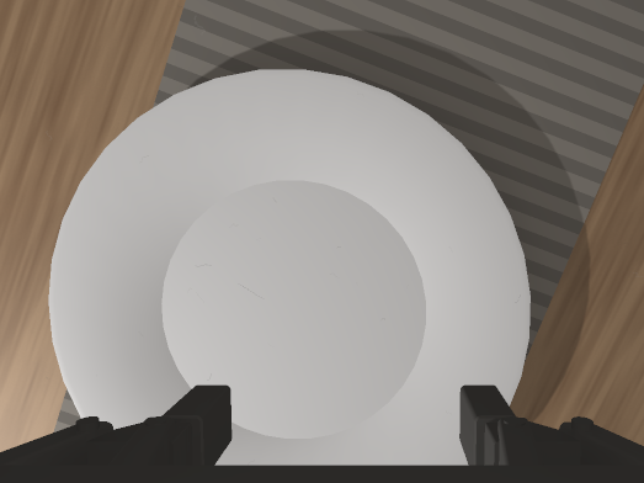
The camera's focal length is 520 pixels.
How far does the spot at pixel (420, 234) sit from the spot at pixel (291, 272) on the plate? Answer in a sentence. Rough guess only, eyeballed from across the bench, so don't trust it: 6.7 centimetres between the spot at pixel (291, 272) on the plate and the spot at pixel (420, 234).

It's about 6.8 centimetres.

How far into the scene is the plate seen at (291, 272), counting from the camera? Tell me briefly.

Looks like 26.7 centimetres.

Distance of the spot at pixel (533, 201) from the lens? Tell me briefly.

25.2 centimetres, roughly.

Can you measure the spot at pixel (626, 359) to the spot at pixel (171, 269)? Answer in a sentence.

My estimate is 24 centimetres.

